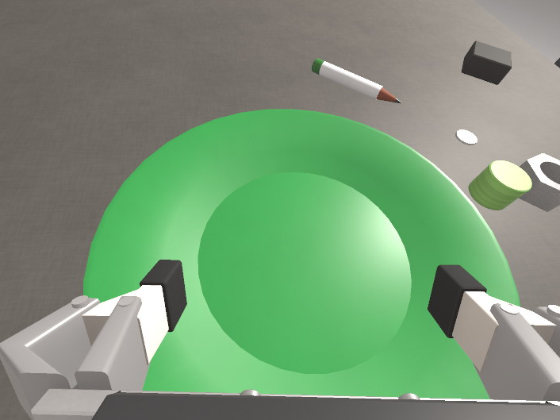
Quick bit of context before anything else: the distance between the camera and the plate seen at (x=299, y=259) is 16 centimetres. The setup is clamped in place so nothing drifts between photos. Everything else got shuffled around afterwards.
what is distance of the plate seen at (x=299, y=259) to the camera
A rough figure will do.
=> 16 centimetres
